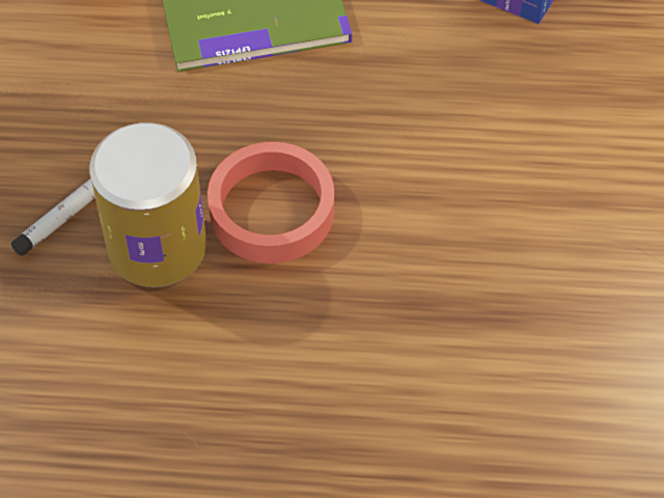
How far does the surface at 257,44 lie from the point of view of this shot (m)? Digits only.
1.311
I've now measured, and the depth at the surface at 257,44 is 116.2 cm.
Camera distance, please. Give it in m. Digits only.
1.162
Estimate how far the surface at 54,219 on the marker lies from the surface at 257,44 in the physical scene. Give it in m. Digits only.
0.2
